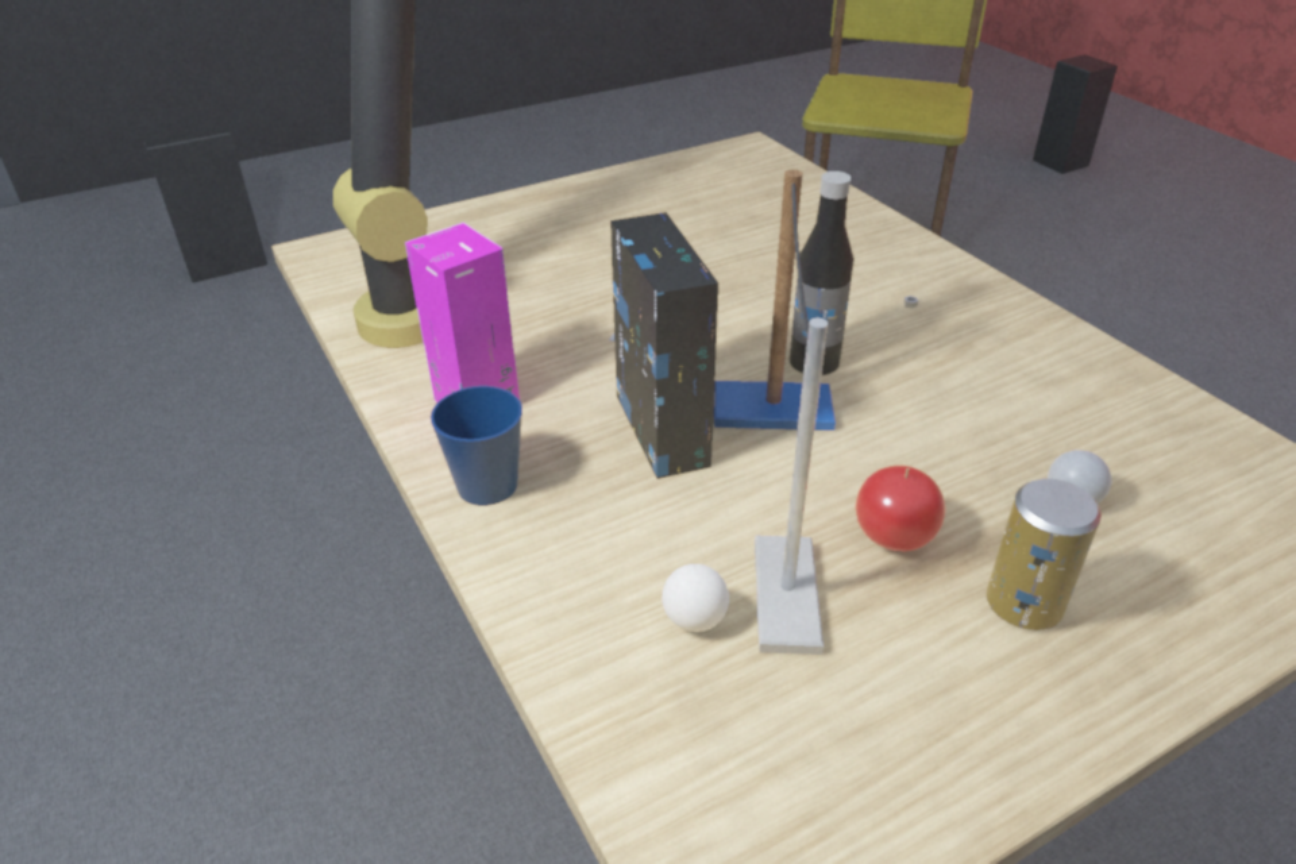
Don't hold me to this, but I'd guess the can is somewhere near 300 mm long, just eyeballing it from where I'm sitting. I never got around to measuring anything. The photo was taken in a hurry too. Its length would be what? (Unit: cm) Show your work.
Distance from the camera ≈ 80.8 cm
Edge pixels: (1017, 627), (1066, 483)
Apparent span = √((1066 - 1017)² + (627 - 483)²) = 152 px
Focal length ≈ 970 px
True span = distance from the camera · apparent span / focal length = 80.8 · 152 / 970 = 12.7 cm
